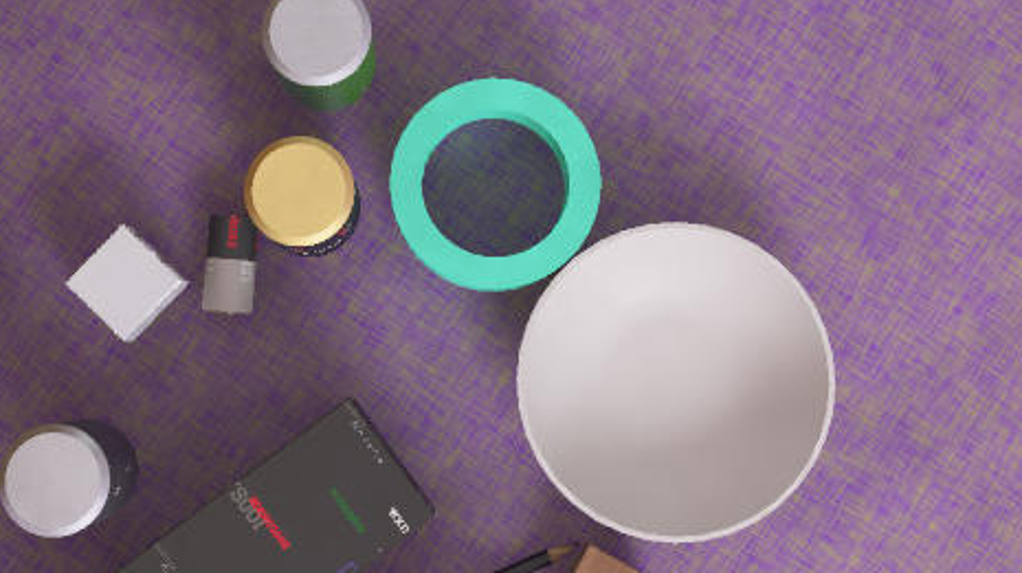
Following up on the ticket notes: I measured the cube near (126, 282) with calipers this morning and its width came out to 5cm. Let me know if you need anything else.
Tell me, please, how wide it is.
5cm.
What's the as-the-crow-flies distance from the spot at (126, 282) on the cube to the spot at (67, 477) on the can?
15cm.
